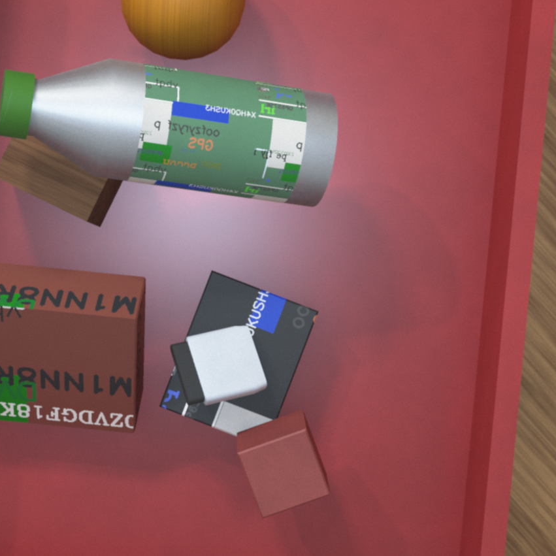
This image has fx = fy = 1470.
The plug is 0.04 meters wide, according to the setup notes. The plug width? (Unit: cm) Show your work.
Physical span = 4.0 cm (from the question)
So the width is 4.0 cm.
